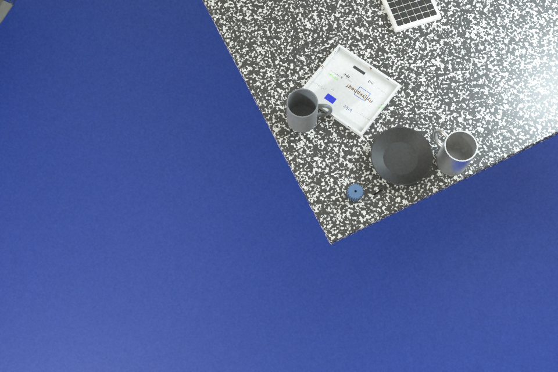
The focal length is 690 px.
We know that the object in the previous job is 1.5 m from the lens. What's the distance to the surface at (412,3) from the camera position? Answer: Approximately 1.9 m
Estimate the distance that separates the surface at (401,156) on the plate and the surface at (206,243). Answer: Approximately 1.1 m
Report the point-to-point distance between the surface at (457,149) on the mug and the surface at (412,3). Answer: Approximately 0.4 m
